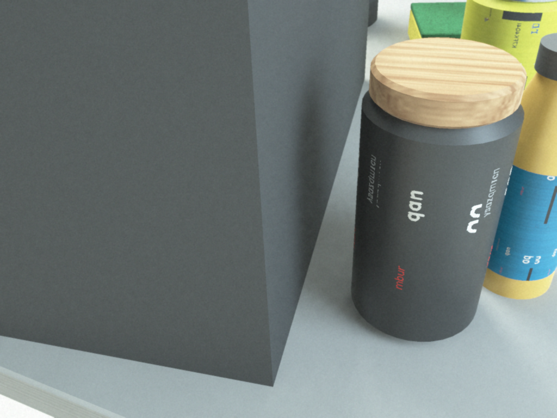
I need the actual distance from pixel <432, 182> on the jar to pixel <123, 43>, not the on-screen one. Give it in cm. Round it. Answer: 14 cm
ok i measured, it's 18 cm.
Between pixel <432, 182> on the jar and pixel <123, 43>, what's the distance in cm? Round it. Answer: 18 cm
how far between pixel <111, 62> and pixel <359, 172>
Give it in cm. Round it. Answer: 17 cm
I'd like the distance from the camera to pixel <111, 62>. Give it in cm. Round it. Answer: 27 cm
